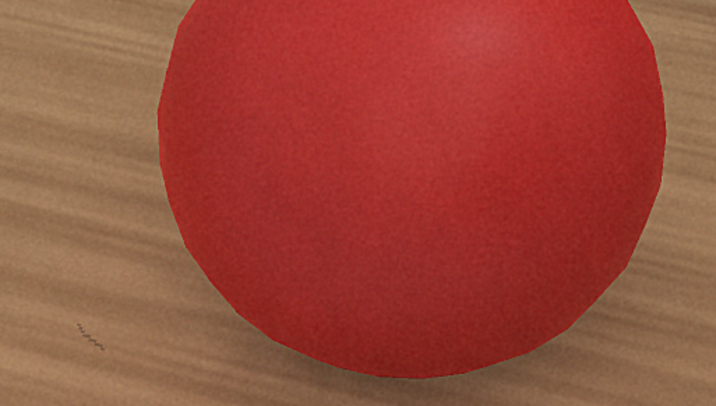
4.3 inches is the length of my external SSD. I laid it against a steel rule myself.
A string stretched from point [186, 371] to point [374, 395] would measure 1.2 inches.
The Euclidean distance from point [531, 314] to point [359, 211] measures 1.3 inches.
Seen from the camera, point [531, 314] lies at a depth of 13.3 inches.
